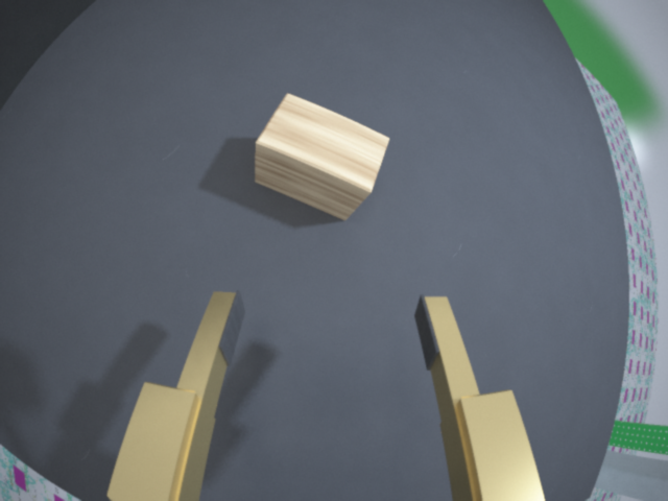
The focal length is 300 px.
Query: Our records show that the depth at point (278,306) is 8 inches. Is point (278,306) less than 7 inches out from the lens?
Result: Nope
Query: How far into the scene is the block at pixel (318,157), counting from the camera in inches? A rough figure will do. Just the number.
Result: 7
